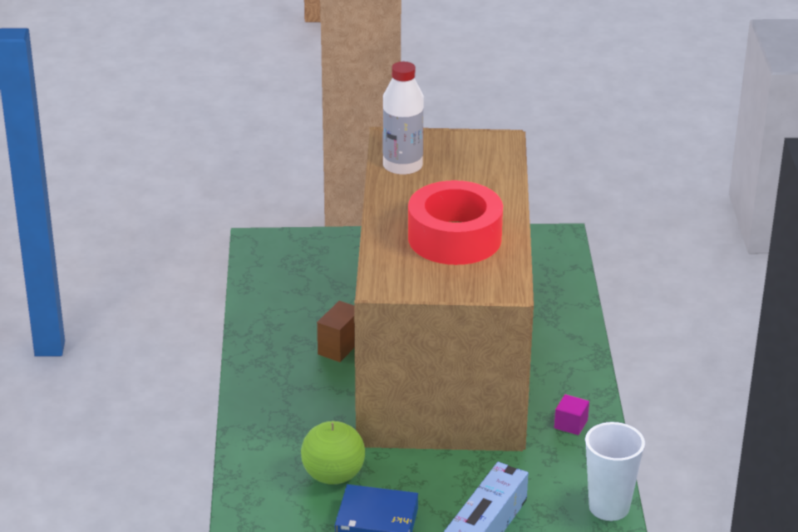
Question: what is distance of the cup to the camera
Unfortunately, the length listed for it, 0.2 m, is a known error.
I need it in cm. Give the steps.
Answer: True size ≈ 11.5 cm
Opposite edges: (615, 422), (615, 519)
Size in the image = 519 - 422 = 97 px
Focal length ≈ 1930 px
Distance from the camera = focal length * true size / size in the image = 1930 * 11.5 / 97 = 228.8 cm
